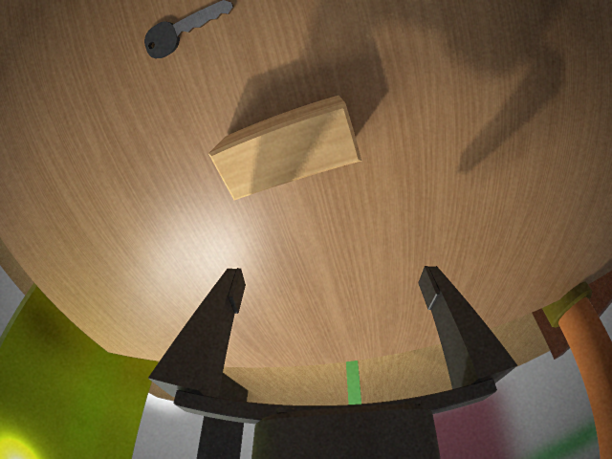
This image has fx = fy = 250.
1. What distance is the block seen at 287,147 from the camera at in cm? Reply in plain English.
The distance between the lens and the block seen at 287,147 is 9.5 cm.
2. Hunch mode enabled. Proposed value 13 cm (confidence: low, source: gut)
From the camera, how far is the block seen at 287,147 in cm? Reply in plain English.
The block seen at 287,147 sits 9.5 cm from the camera.
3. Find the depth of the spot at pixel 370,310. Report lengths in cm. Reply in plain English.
Seen from the camera, the spot at pixel 370,310 lies at a depth of 20.7 cm.
